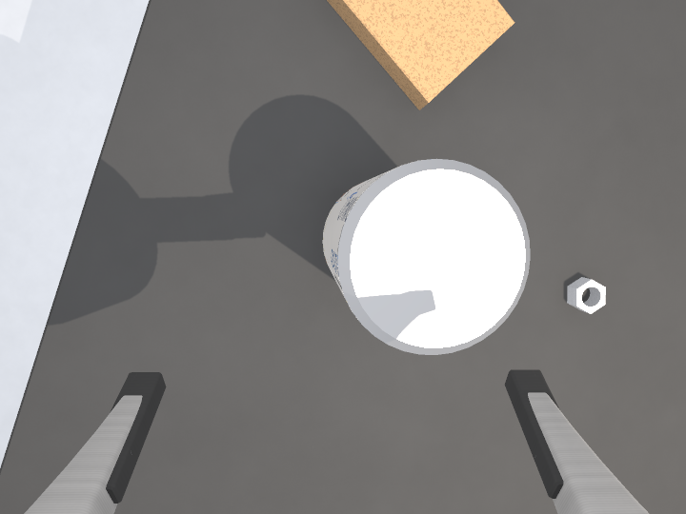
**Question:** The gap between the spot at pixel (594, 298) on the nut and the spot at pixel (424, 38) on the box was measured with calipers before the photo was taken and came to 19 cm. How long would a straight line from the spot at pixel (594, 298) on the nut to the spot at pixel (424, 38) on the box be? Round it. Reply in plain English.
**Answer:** According to the information above, 19 cm.

